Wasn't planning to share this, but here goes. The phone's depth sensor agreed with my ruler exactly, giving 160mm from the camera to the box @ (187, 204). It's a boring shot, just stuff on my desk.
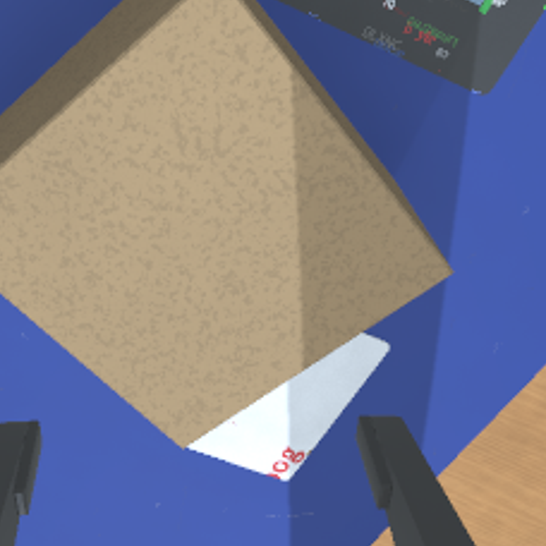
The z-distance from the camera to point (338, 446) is 268mm.
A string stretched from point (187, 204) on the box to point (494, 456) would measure 974mm.
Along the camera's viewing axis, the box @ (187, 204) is 160mm out.
